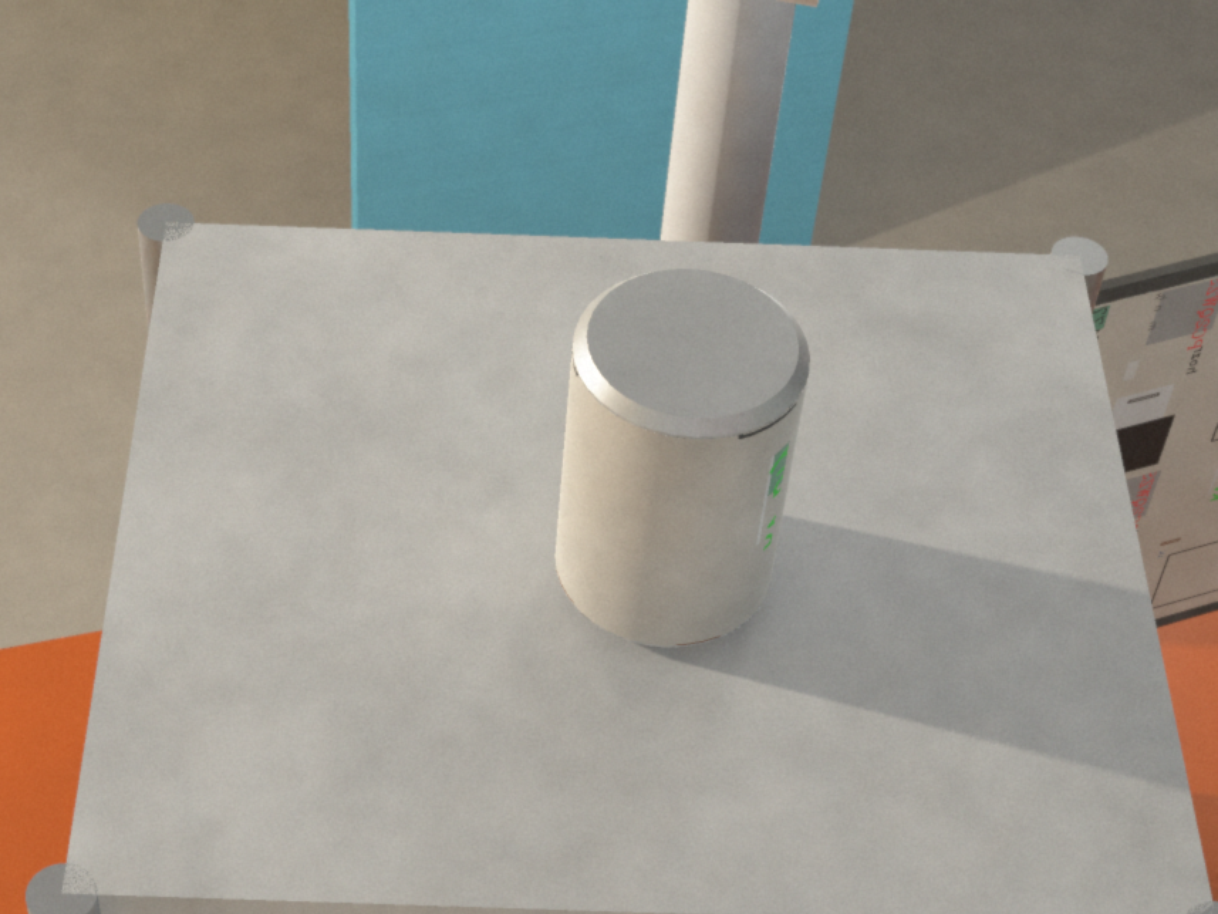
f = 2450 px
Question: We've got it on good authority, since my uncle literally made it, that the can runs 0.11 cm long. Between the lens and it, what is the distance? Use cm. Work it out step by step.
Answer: 0.11 cm can't be right, so I'll go by the picture.
Actual span ≈ 12.5 cm
Edge pixels: (666, 645), (698, 270)
Span in pixels = √((698 - 666)² + (645 - 270)²) = 376 px
Depth = focal length · actual span / span in pixels = 2450 · 12.5 / 376 = 81.4 cm
